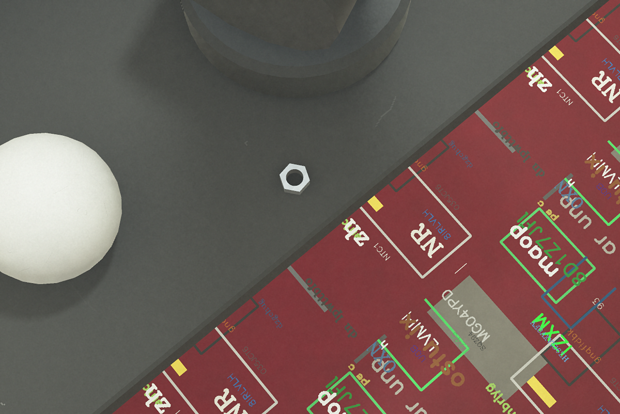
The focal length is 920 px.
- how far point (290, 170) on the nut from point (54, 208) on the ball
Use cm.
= 11.7
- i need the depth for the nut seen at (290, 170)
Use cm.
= 44.1
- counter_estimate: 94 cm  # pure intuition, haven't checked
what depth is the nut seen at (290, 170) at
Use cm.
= 44.1
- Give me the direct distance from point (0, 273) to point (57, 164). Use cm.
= 8.3
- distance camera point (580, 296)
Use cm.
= 134.9
